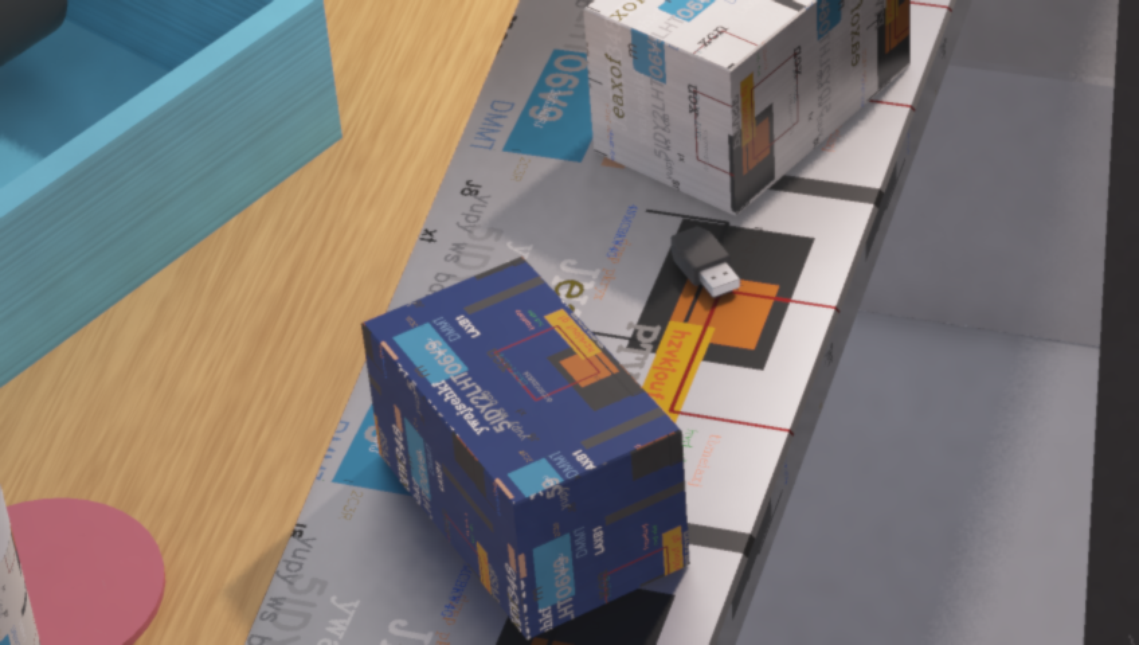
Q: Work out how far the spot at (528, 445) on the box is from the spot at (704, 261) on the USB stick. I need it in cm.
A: 18.5
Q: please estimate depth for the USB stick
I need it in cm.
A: 131.3
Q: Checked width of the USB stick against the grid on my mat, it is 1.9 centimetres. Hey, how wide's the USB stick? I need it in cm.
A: 1.9
